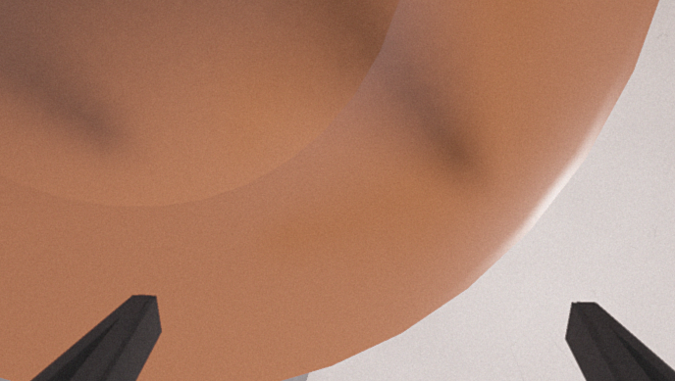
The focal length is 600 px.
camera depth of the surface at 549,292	15.4 centimeters
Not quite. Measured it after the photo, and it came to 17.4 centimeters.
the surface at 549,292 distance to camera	17.4 centimeters
